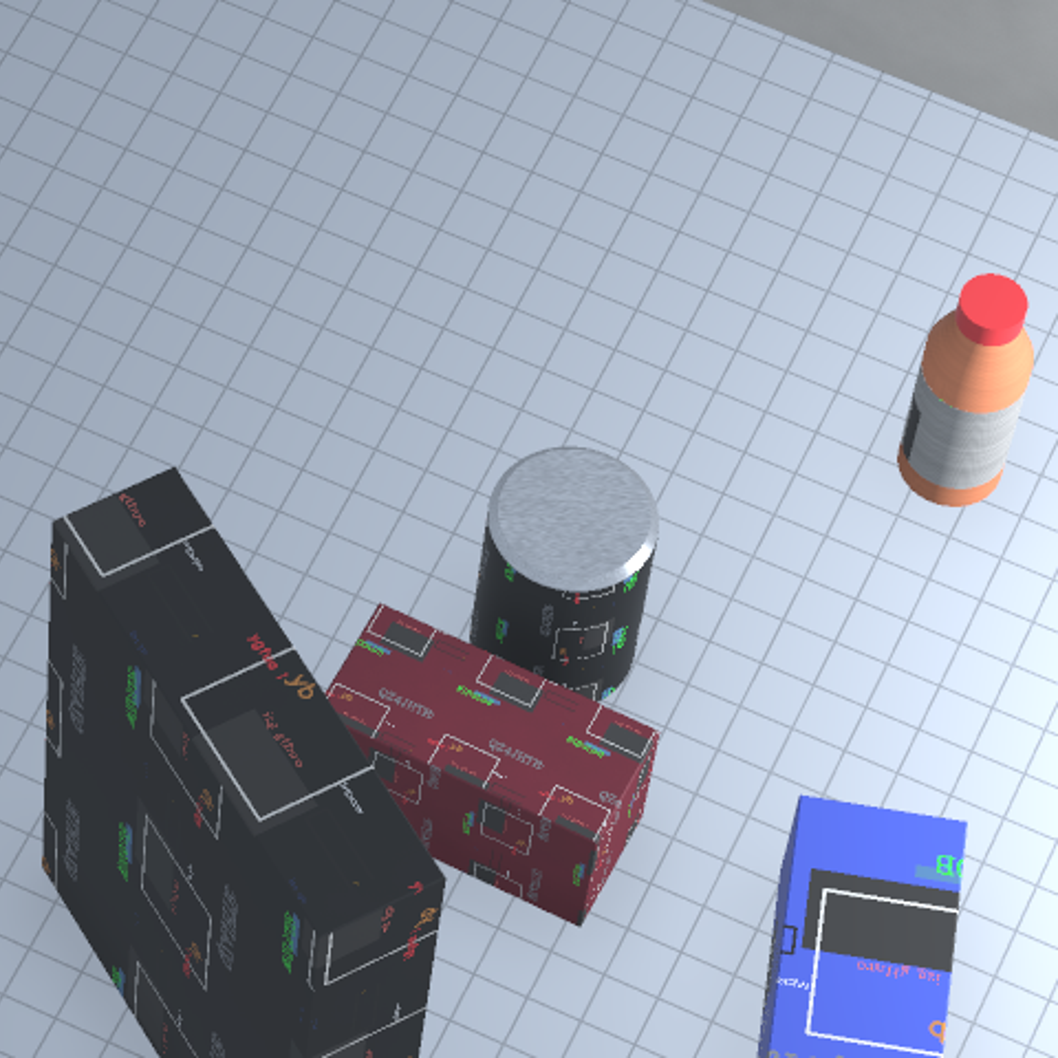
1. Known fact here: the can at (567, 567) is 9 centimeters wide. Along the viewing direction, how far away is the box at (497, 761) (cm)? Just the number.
299
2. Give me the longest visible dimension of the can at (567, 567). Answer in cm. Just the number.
13
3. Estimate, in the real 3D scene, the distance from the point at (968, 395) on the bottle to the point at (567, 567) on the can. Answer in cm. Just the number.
27
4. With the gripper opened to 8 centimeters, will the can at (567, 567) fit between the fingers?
No
